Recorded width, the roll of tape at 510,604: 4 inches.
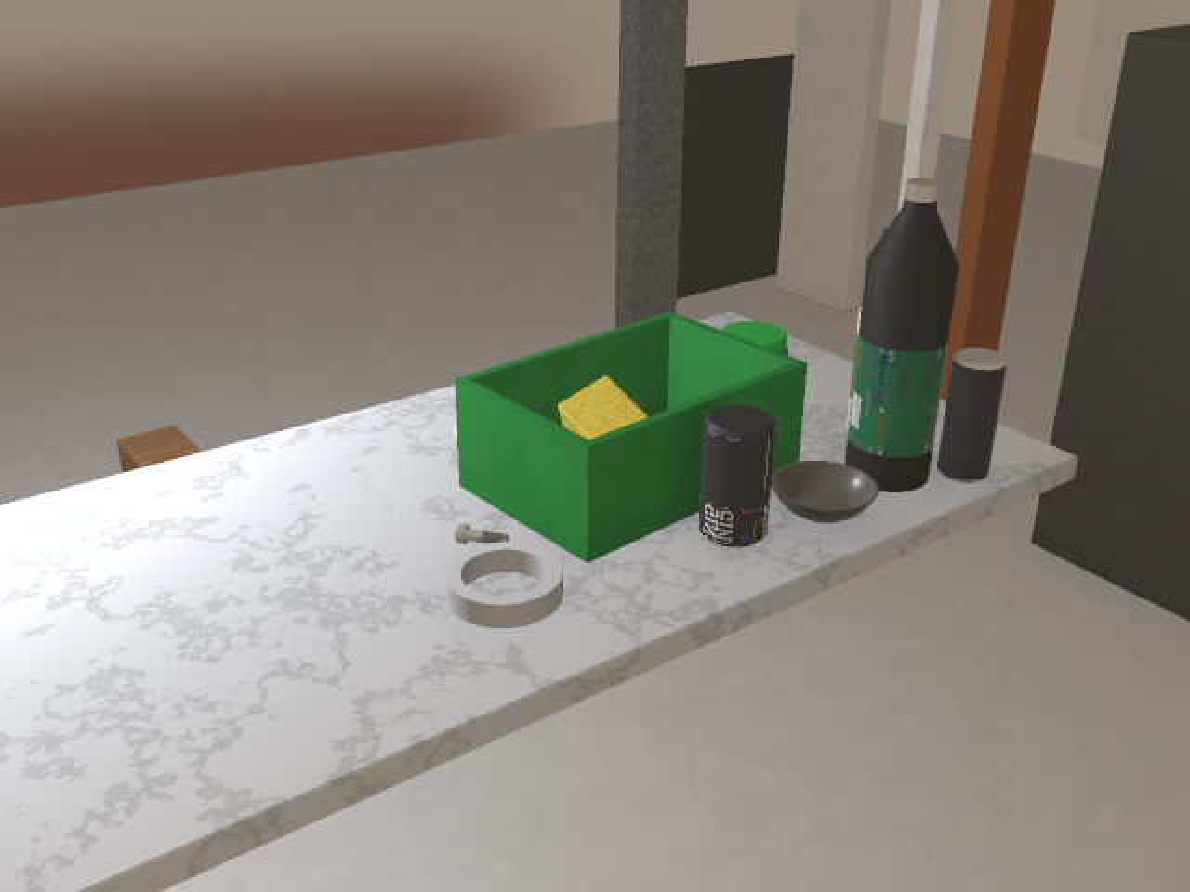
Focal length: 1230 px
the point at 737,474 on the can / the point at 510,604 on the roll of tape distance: 10 inches
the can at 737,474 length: 5 inches
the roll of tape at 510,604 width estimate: 4 inches
